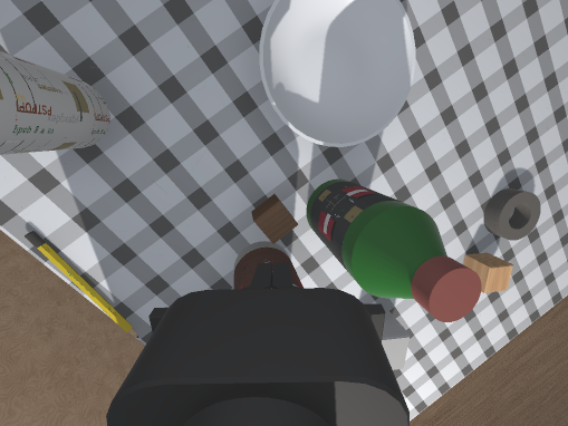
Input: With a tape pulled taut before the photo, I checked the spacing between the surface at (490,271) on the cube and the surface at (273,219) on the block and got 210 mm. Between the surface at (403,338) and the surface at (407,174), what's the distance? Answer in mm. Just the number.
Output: 142
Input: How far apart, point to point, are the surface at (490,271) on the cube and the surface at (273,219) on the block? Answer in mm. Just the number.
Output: 210
